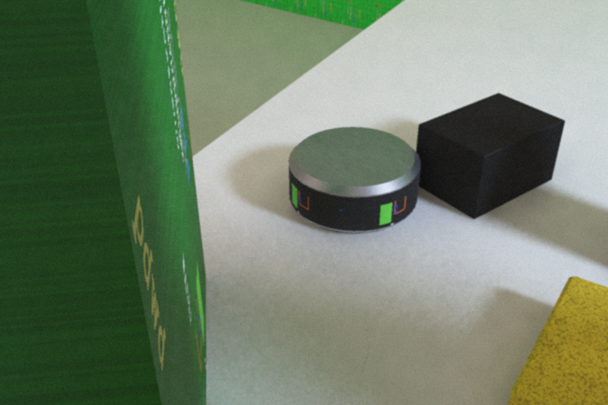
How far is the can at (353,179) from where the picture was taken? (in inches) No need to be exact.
16 inches

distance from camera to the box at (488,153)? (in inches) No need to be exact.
16 inches

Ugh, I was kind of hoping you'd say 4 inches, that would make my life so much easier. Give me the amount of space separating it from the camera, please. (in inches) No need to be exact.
16 inches

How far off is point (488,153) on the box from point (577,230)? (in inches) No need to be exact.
3 inches

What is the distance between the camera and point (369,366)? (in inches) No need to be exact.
13 inches

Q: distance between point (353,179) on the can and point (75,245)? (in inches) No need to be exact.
11 inches

